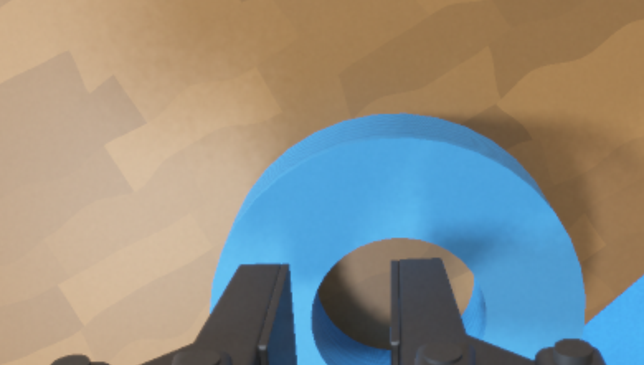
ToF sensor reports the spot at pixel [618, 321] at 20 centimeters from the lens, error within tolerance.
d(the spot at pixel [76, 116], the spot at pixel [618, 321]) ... 12.6 centimeters.
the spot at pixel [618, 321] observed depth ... 20 centimeters.
